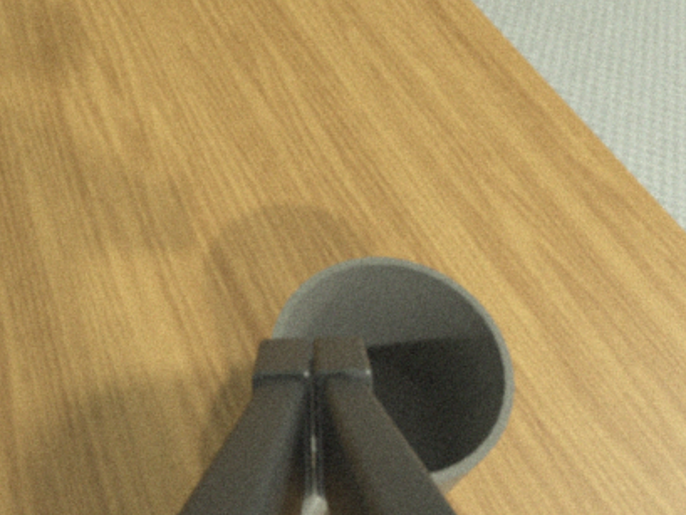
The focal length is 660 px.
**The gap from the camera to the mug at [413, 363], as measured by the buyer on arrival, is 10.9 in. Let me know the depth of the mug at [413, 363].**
10.9 in

